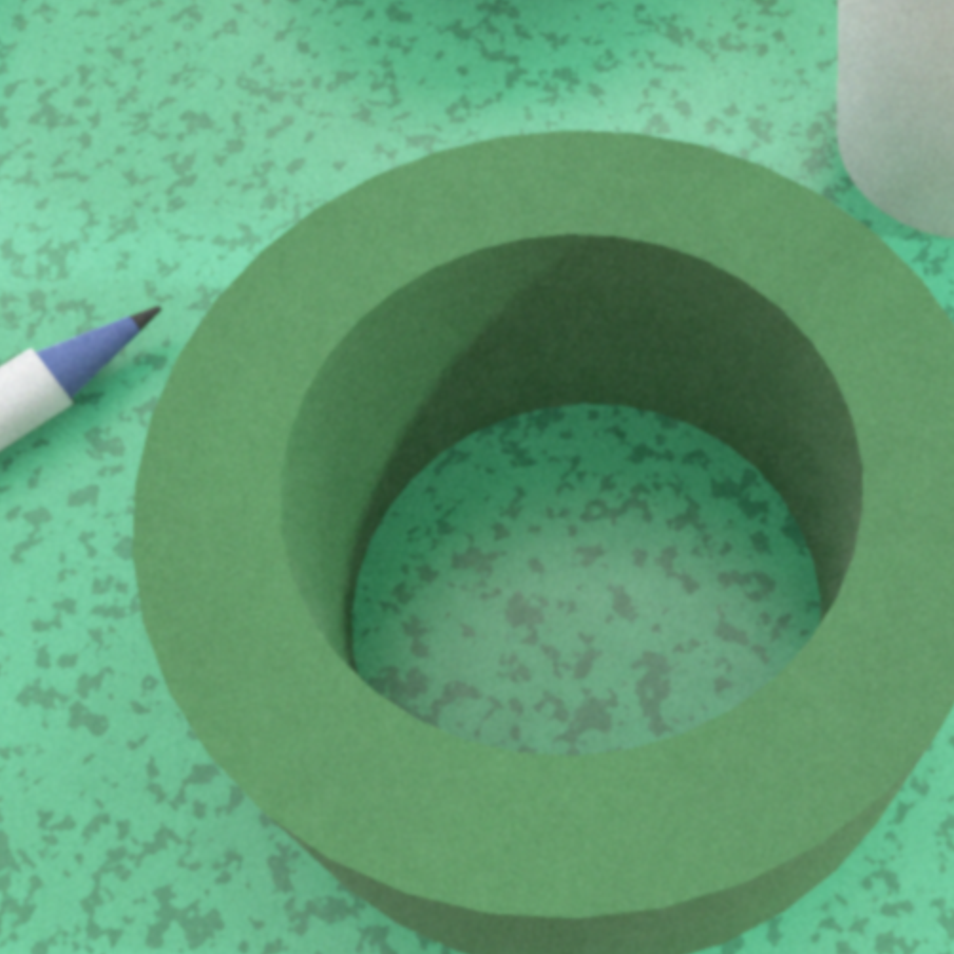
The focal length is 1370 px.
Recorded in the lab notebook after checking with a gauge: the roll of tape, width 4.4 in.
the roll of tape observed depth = 8.3 in.
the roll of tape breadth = 4.4 in.
